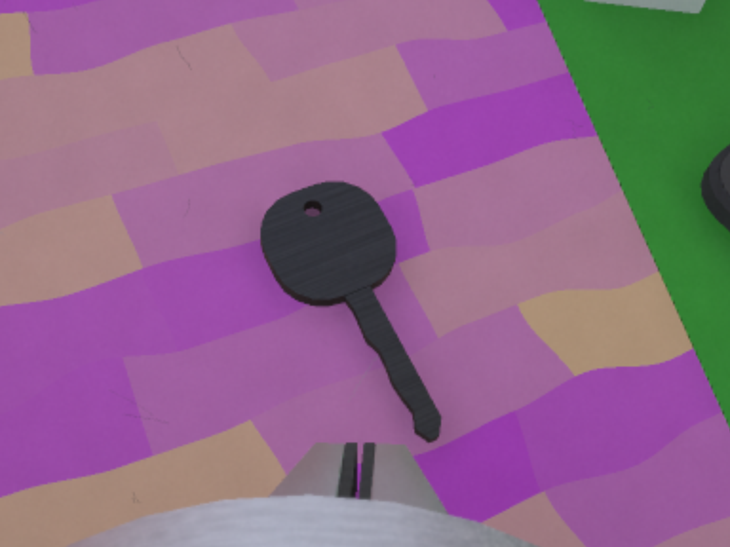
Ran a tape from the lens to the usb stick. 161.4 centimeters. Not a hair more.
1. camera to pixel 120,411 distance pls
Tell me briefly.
The range from the camera to pixel 120,411 is 19.9 centimeters.
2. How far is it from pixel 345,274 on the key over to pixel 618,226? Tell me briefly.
Straight-line distance, pixel 345,274 on the key to pixel 618,226: 6.3 centimeters.
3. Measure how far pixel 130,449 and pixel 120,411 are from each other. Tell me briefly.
Between pixel 130,449 and pixel 120,411, the distance is 0.8 centimeters.
